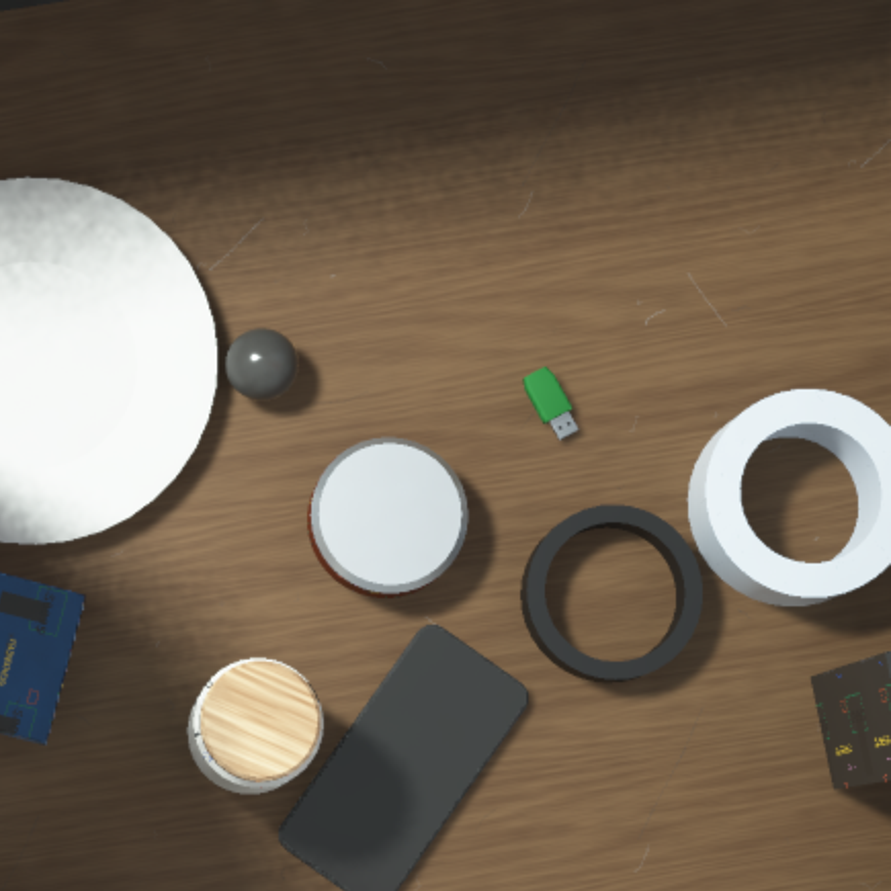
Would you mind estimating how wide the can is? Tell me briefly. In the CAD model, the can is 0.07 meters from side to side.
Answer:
0.07 meters wide.
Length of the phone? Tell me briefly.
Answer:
0.12 meters.
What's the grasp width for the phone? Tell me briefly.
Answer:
0.06 meters
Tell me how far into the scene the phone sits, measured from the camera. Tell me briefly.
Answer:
It's 1.35 meters away.
